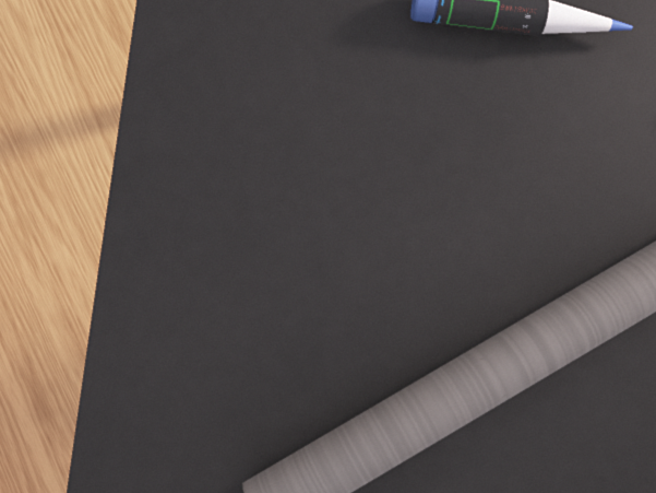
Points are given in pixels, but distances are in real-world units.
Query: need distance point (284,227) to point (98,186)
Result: 12.2 inches
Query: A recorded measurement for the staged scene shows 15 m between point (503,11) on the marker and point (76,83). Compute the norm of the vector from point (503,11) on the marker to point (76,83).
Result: It looks closer to 15.3 inches, so I'd double-check that 15 m.
